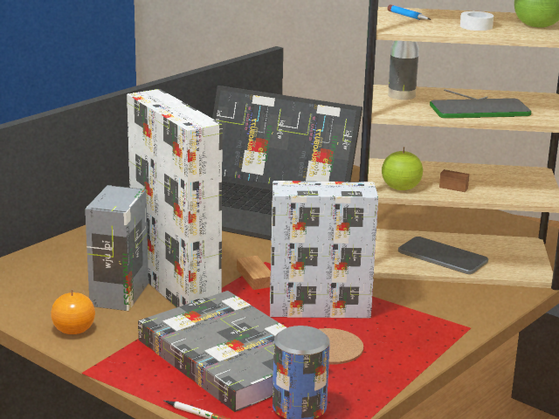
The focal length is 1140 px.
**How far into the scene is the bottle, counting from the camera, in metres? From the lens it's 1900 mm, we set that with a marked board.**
1.9

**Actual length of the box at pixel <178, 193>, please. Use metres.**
0.33

